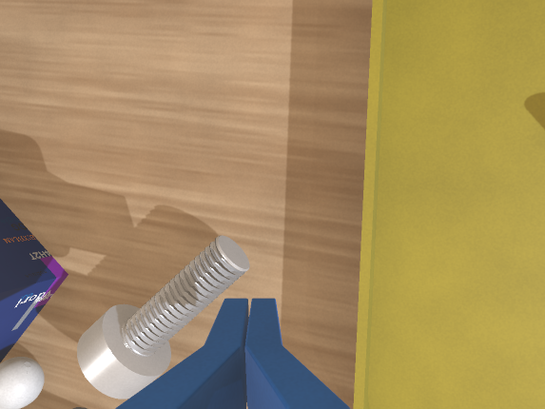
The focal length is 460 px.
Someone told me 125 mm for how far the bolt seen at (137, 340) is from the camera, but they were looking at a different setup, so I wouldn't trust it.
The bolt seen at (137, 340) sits 161 mm from the camera.
